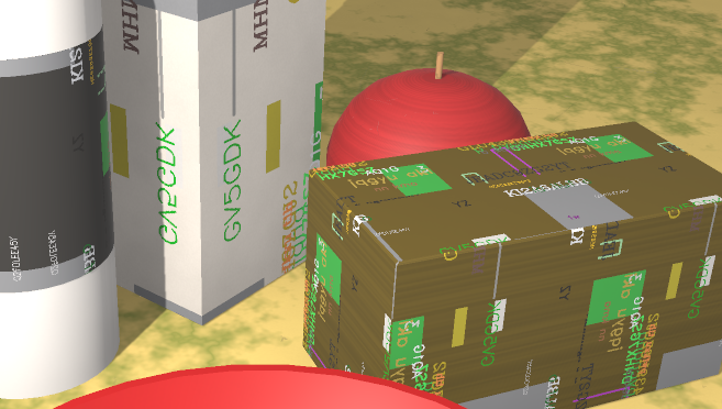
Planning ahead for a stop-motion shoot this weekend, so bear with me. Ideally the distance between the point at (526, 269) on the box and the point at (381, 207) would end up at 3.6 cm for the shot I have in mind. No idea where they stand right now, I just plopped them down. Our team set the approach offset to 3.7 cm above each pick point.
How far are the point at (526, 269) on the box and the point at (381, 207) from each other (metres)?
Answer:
0.047 m.
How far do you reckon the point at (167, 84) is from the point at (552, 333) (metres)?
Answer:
0.147 m.
